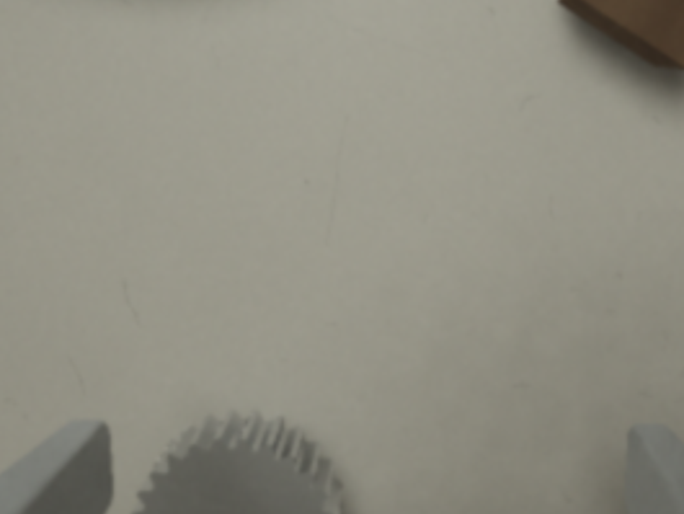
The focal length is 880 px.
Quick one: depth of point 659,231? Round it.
Estimated at 21 cm.
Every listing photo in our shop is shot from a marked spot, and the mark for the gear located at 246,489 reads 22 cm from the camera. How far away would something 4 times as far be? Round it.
It works out to 88 cm.
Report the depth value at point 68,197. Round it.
The depth is 22 cm.
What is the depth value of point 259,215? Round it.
The camera is 22 cm from point 259,215.
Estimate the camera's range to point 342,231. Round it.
It's 22 cm away.
